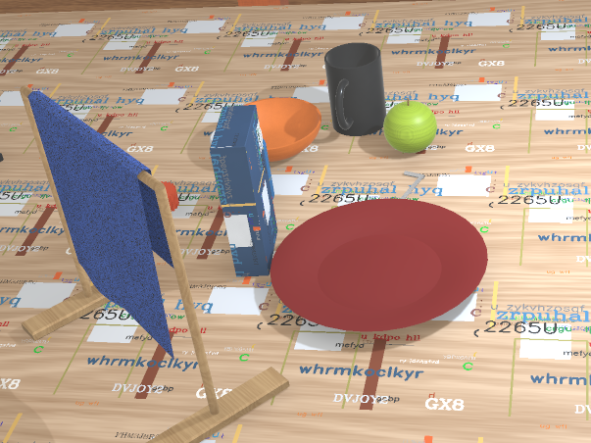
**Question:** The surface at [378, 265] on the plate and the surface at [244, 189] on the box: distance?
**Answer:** 0.18 m

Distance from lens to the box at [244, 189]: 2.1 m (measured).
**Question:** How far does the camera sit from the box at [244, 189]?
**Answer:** 2.1 m

